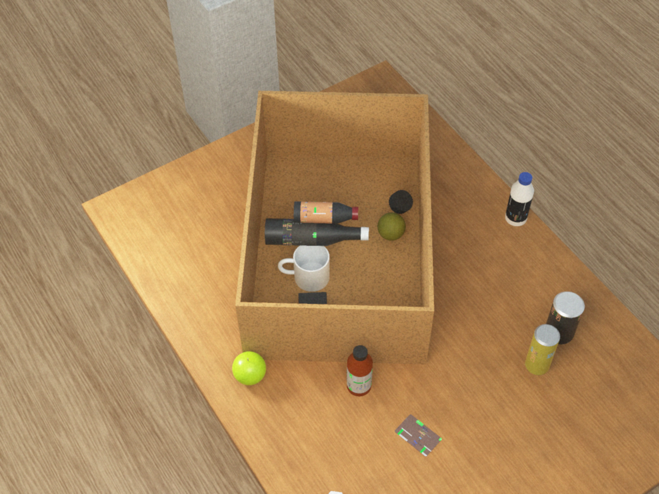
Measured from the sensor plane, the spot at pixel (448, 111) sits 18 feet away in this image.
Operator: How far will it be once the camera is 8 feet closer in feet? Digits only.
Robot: 10
